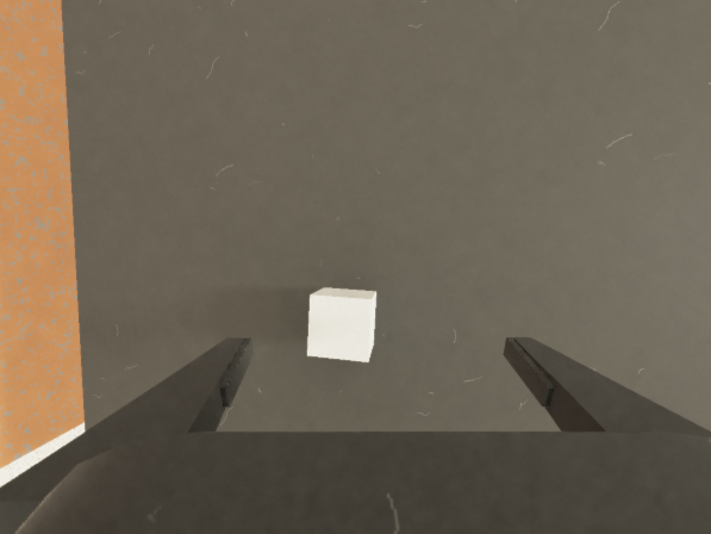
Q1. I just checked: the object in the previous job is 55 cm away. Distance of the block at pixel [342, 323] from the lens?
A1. About 14.5 cm from the camera.

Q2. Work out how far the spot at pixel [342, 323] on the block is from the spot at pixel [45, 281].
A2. The distance is about 35.6 cm.

